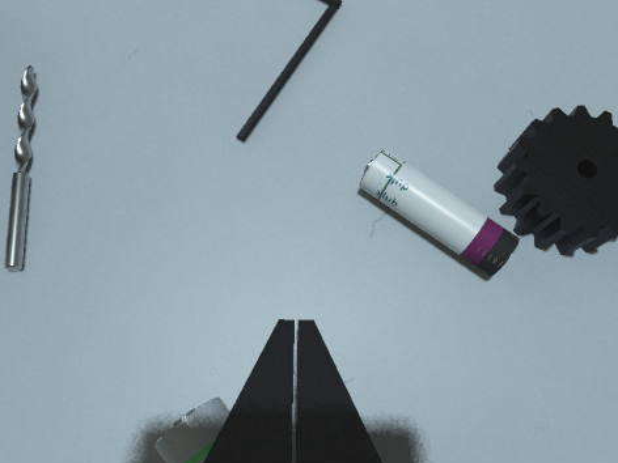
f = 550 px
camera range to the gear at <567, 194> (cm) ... 16.6
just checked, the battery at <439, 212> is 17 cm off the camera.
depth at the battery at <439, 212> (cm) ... 17
